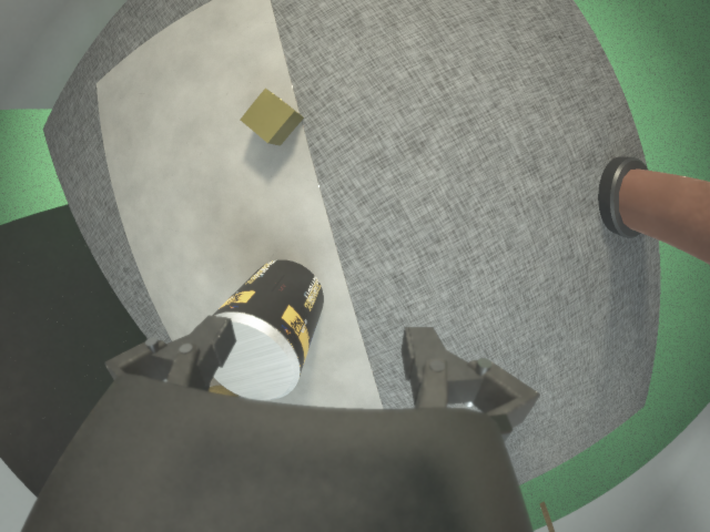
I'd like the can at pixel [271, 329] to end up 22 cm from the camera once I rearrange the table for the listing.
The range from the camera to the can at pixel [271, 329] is 16.1 cm.
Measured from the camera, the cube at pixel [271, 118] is 18.8 cm away.
